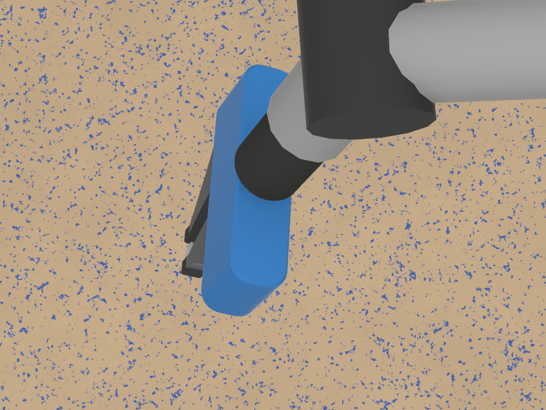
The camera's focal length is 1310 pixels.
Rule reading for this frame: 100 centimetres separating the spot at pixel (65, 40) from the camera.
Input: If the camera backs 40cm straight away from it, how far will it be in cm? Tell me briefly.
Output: That would be 140cm.
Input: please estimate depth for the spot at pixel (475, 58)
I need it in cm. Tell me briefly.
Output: The camera is 59cm from the spot at pixel (475, 58).
